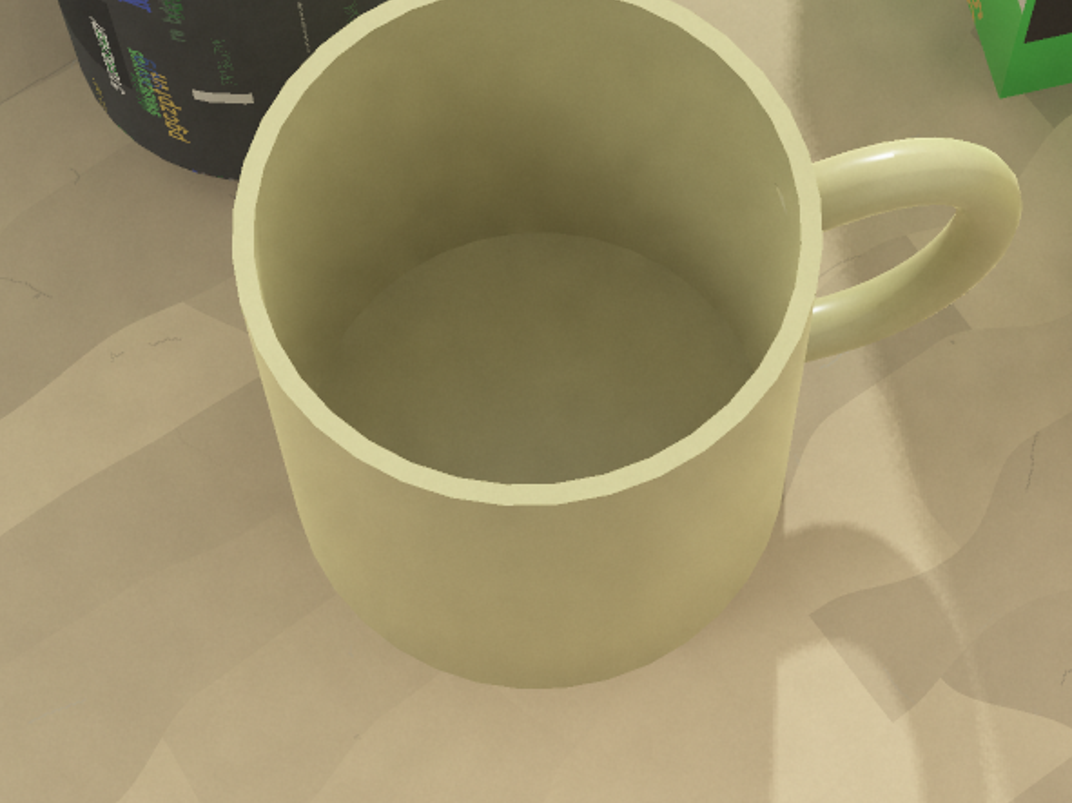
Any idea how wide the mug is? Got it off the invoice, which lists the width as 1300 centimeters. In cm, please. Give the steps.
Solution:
1300 centimeters can't be right, so I'll go by the picture.
Depth ≈ 44.9 cm
Endpoints: (289, 81), (784, 470)
Apparent size = √((784 - 289)² + (470 - 81)²) = 630 px
Focal length ≈ 3050 px
Actual size = depth × apparent size / focal length = 44.9 × 630 / 3050 = 9.3 cm
